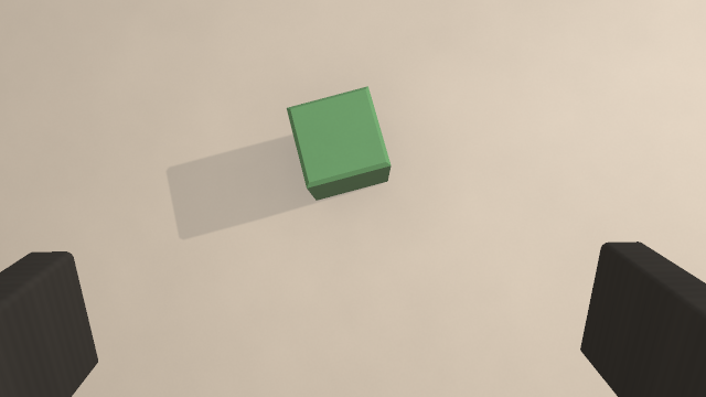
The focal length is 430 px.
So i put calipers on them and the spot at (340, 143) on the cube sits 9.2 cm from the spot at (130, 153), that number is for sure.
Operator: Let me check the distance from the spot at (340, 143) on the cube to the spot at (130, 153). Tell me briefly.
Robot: Straight line: 9.2 cm.
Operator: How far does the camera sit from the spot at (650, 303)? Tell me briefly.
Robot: That's 6.7 cm.
